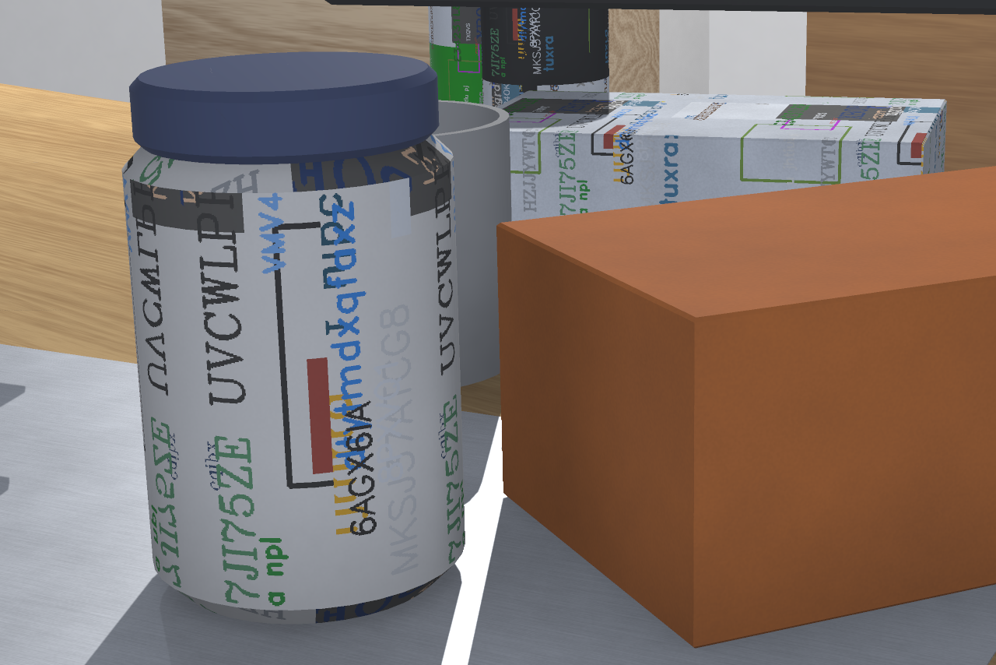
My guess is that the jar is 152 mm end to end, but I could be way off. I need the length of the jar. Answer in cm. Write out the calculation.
Depth ≈ 42.3 cm
Edge pixels: (281, 53), (313, 622)
Size in the image = sqrt((313 - 281)^2 + (622 - 53)^2) = 570 px
Focal length ≈ 1890 px
True size = depth * size in the image / focal length = 42.3 * 570 / 1890 = 12.8 cm
